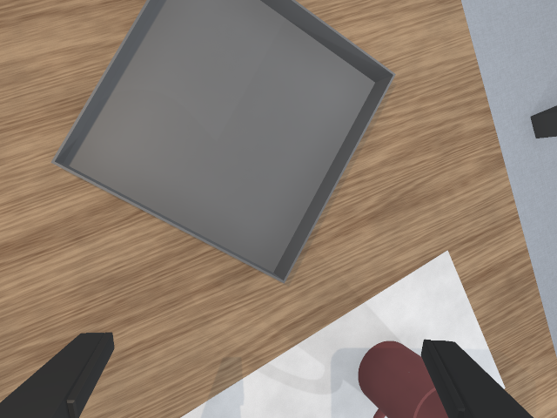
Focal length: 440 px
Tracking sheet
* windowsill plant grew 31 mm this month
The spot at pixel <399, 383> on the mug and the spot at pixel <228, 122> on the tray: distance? About 304 mm.
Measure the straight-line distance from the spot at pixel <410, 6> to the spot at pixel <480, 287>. About 337 mm.
